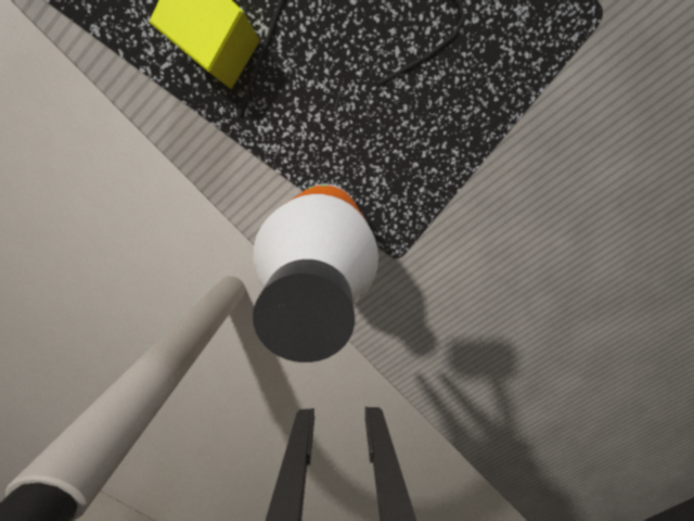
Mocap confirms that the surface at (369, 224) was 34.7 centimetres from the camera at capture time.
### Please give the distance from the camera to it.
34.7 centimetres

